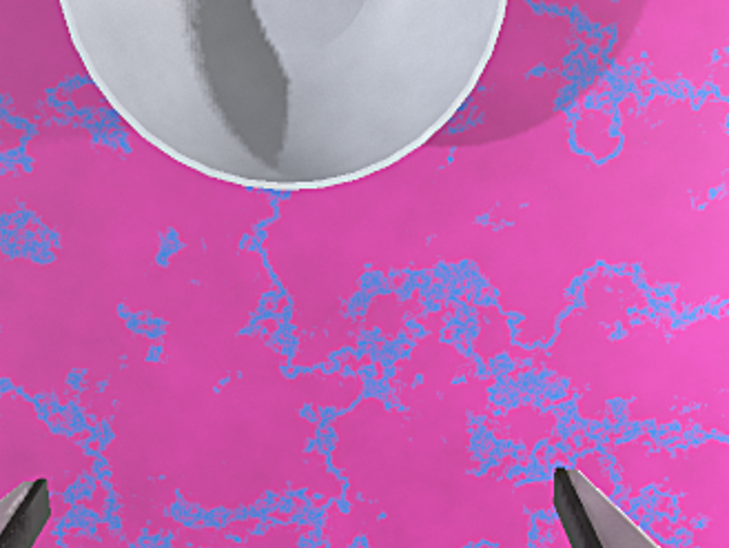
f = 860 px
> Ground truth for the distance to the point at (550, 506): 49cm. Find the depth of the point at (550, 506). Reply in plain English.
49cm.
